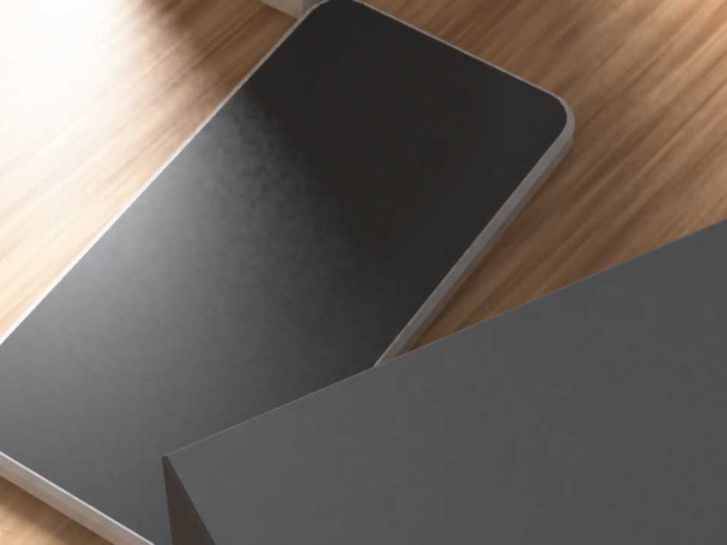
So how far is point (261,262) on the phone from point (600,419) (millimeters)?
The direct distance between point (261,262) on the phone and point (600,419) works out to 127 millimeters.
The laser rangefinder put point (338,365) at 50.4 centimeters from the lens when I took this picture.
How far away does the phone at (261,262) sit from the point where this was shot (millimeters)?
The scene depth at the phone at (261,262) is 521 millimeters.
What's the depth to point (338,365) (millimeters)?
The depth of point (338,365) is 504 millimeters.
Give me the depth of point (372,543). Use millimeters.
The depth of point (372,543) is 402 millimeters.
